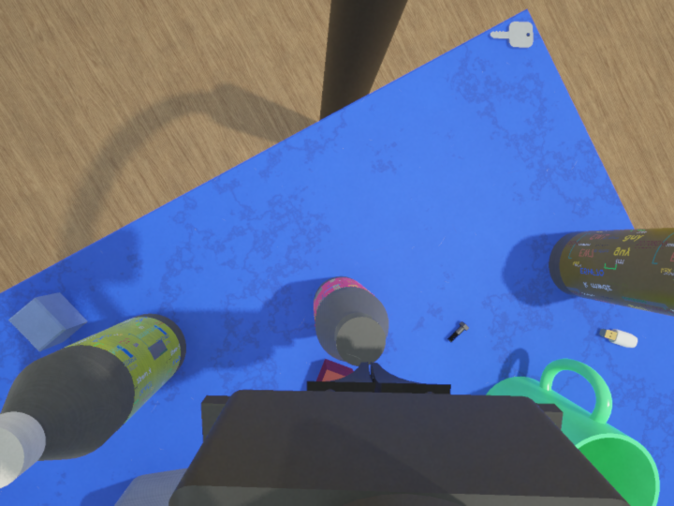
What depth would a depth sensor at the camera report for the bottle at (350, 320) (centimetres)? The bottle at (350, 320) sits about 20.3 cm away.
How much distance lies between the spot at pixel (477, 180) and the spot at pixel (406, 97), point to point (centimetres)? About 10.6 cm.
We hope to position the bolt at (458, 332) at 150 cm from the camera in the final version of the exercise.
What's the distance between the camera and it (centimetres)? Roughly 33.5 cm from the viewpoint.
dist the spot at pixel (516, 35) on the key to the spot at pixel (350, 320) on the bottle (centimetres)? Just about 32.9 cm.
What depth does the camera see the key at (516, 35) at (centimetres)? It's about 33.3 cm away.
